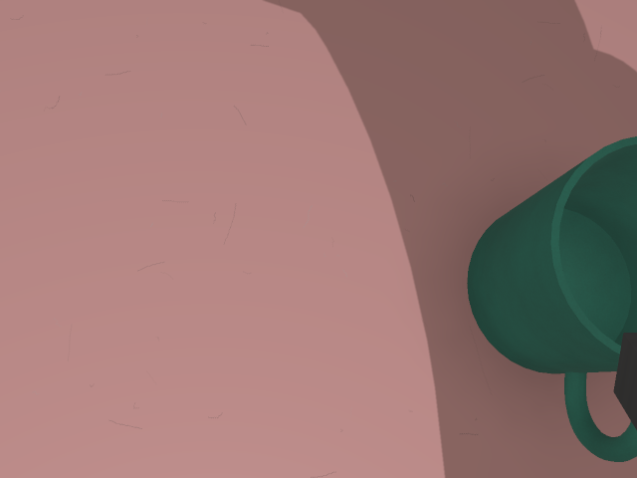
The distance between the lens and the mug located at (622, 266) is 40 centimeters.
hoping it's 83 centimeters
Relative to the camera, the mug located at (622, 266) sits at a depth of 40 centimeters.
